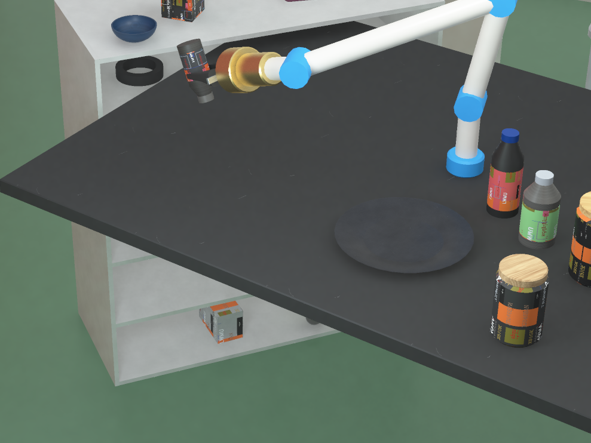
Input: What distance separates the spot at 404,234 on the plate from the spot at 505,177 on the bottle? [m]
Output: About 0.2 m
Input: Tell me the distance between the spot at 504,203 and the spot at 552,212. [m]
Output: About 0.12 m
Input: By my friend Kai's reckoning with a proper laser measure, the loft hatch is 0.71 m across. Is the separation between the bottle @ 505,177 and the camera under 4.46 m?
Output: Yes
